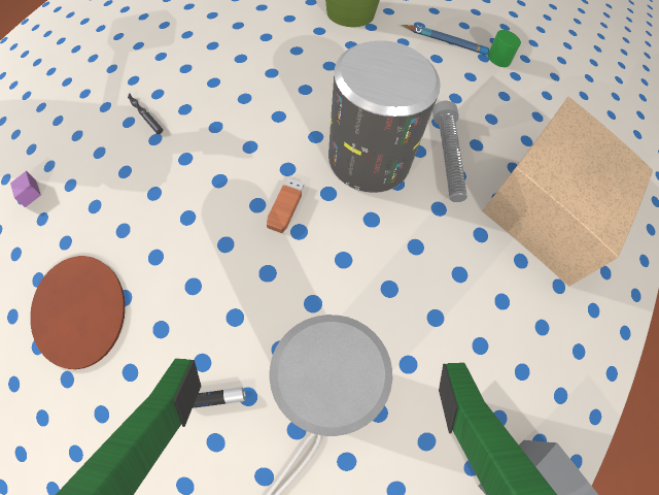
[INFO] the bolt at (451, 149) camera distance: 13.9 inches
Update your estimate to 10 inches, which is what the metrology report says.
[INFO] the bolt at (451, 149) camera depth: 10 inches
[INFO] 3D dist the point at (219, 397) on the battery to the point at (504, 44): 12.5 inches
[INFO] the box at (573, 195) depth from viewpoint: 7.8 inches
